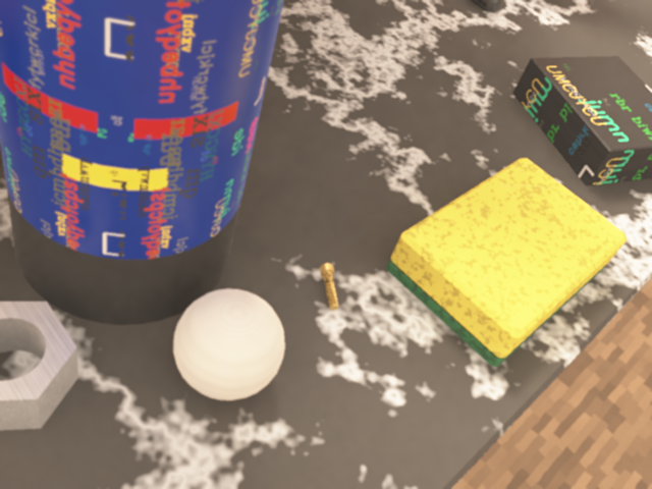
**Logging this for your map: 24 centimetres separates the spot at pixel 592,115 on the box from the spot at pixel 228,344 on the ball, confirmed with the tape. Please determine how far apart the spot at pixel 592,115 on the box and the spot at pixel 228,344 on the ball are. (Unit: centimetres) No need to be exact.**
24

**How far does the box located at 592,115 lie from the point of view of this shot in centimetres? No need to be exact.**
36

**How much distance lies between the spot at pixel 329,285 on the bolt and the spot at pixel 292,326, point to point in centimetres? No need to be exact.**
2

